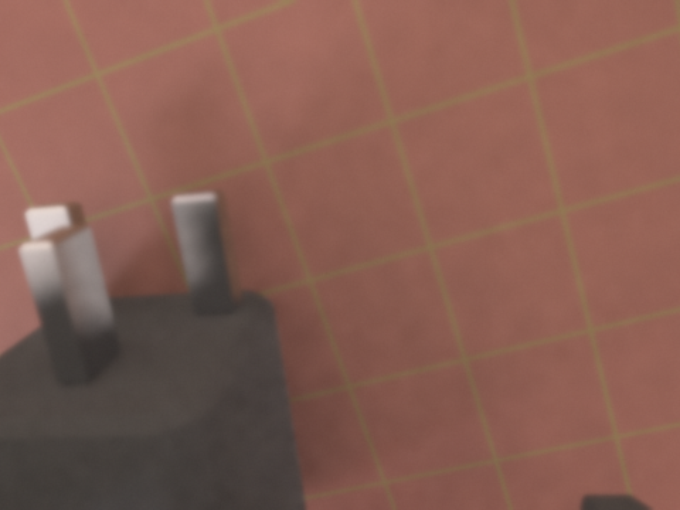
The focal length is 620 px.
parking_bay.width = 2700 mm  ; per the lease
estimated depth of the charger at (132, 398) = 69 mm.
